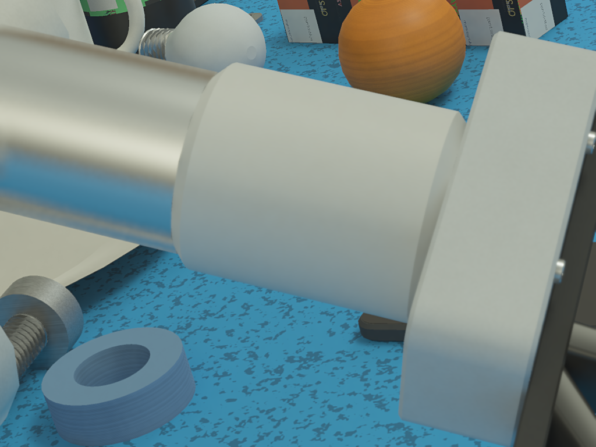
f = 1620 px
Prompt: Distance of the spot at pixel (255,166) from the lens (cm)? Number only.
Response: 33.9

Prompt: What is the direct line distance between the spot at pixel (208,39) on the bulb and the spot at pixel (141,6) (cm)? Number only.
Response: 9.5

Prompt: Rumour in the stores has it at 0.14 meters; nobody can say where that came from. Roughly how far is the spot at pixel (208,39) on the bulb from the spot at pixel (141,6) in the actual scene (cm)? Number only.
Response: 9.5

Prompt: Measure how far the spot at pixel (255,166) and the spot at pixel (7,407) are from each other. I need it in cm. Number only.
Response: 13.9

